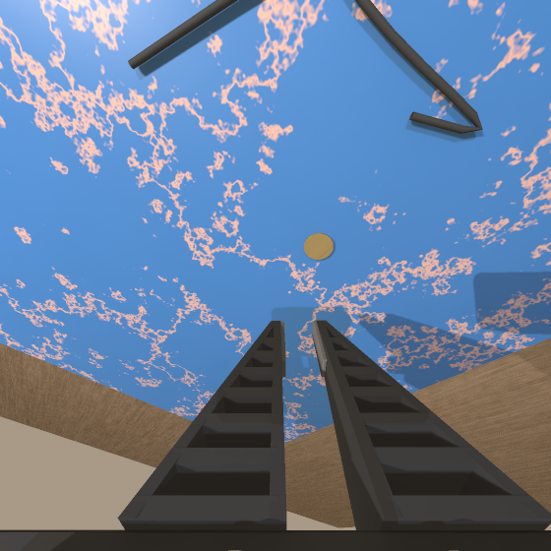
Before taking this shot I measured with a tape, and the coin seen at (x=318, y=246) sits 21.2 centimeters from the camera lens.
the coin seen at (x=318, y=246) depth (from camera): 21.2 centimeters
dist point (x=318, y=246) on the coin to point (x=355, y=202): 5 centimeters
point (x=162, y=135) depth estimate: 17.6 centimeters
